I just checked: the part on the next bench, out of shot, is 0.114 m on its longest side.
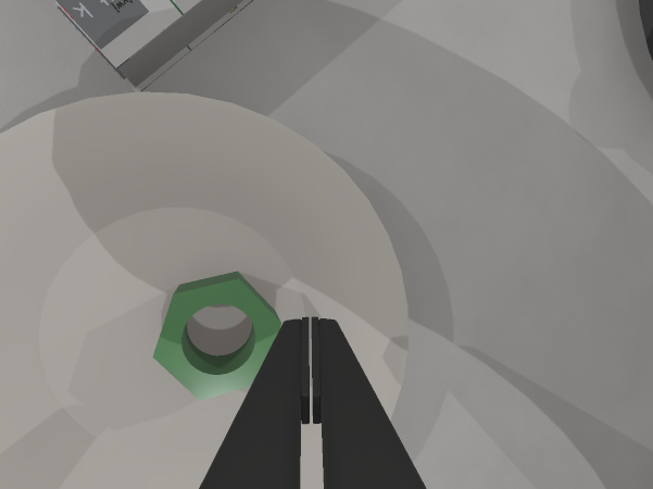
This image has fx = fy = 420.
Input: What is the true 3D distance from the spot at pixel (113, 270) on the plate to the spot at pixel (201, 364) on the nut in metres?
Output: Around 0.048 m
